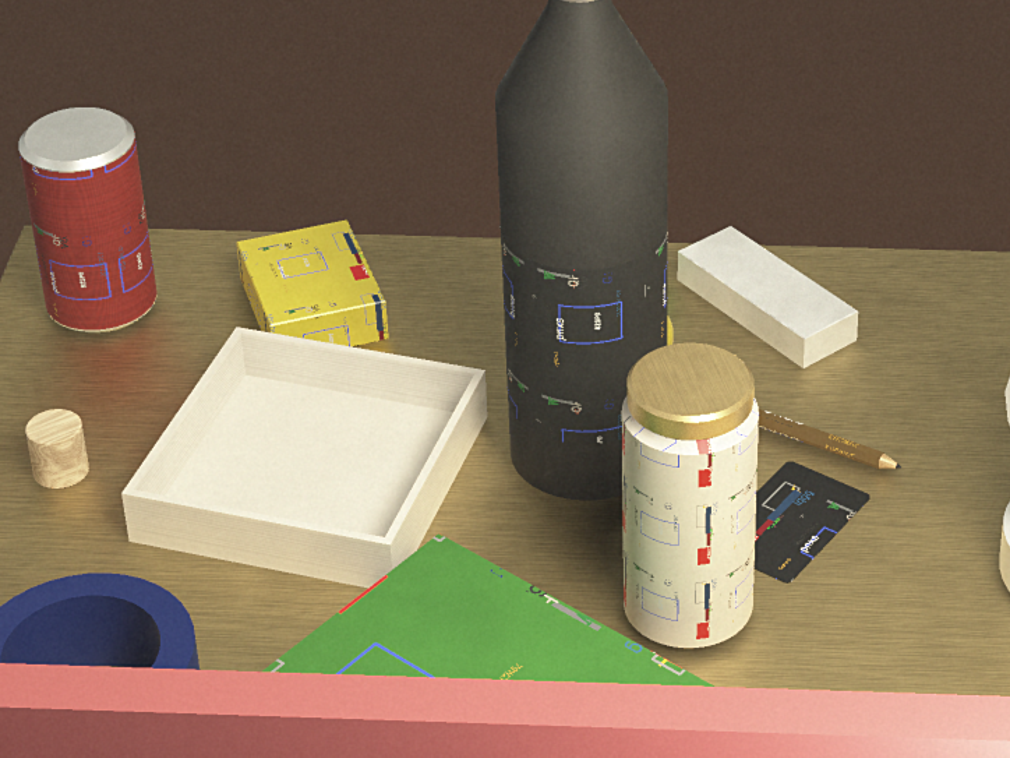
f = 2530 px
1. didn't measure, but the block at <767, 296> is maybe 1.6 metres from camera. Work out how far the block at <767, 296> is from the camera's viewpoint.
1.5 metres
